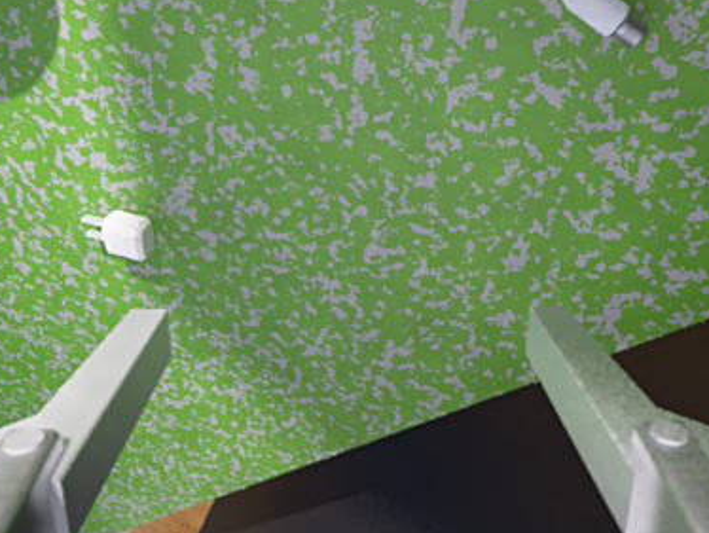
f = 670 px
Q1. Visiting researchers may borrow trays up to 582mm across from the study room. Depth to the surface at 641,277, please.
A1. Roughly 382mm

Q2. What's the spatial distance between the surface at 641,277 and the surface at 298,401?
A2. Roughly 284mm

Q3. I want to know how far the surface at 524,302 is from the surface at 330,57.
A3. Roughly 190mm

